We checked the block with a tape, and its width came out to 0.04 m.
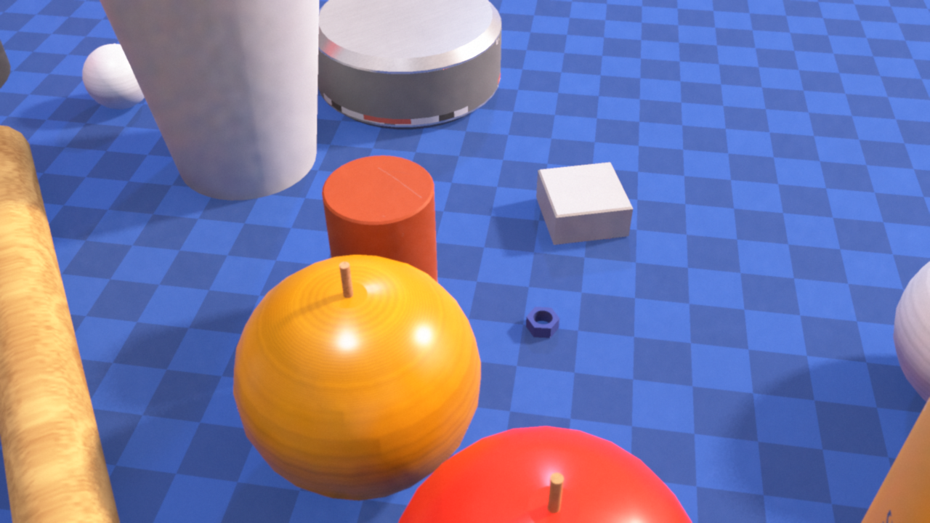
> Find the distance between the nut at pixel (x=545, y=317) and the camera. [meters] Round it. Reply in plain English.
0.37 m from the camera.
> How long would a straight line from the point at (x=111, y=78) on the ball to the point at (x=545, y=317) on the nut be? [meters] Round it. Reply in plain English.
0.27 m
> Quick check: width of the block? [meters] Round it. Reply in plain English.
Using the given value, 0.04 m.
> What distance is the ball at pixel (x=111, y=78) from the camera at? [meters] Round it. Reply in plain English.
Depth: 0.47 m.
